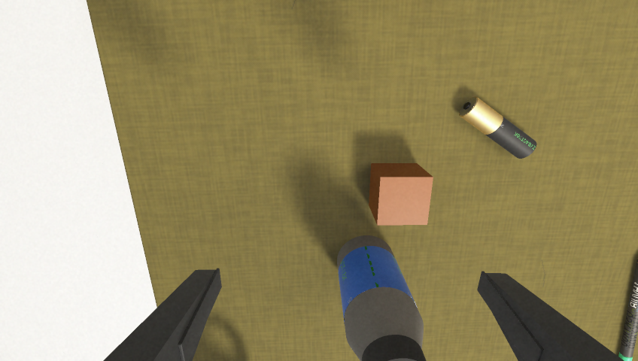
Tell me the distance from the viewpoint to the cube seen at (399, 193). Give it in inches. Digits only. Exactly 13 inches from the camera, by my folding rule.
13
